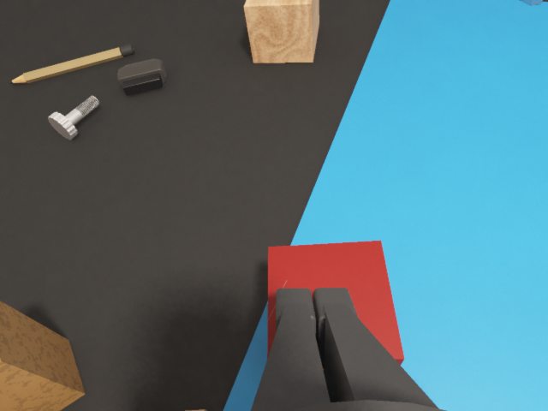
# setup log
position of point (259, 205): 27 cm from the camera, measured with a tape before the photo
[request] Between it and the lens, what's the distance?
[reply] 27 cm.
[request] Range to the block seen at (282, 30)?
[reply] 34.2 cm.
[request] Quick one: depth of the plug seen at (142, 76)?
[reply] 36.1 cm.
